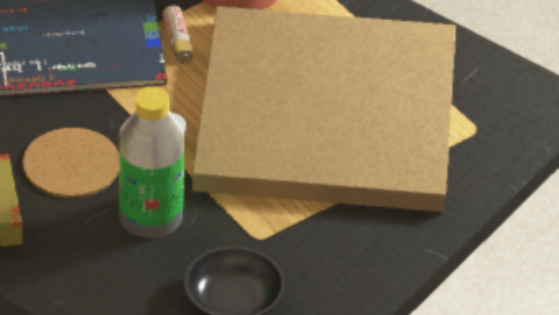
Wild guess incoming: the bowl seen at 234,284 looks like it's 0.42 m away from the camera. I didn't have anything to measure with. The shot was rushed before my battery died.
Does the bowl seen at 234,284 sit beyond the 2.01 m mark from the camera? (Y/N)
Y

